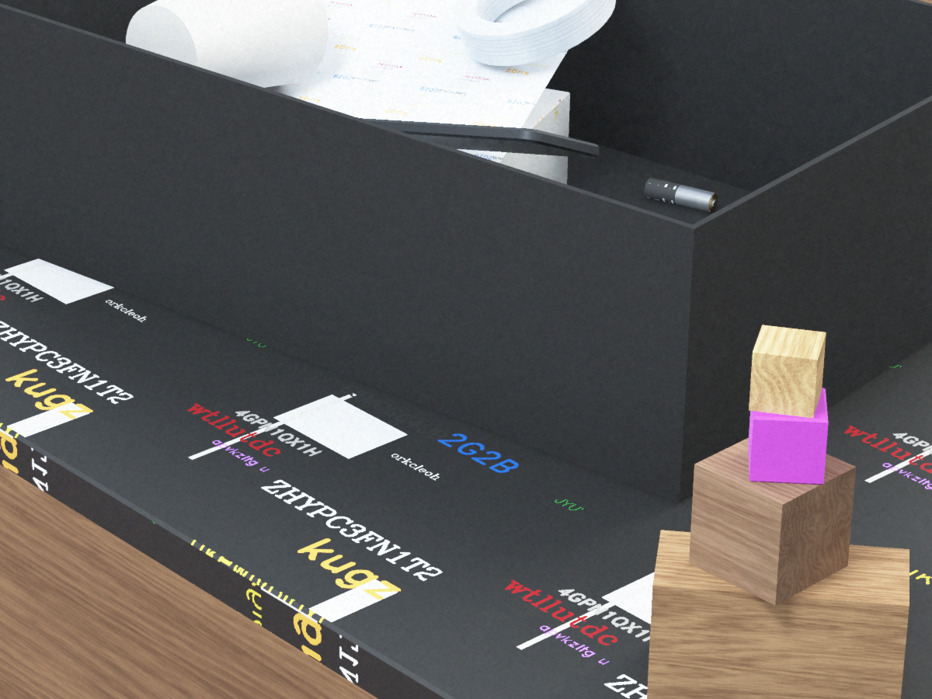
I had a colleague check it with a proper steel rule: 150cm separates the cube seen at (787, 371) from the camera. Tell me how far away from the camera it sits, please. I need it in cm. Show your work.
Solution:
Distance from the camera = 150.0 cm (from the question)
So the depth is 150.0 cm.
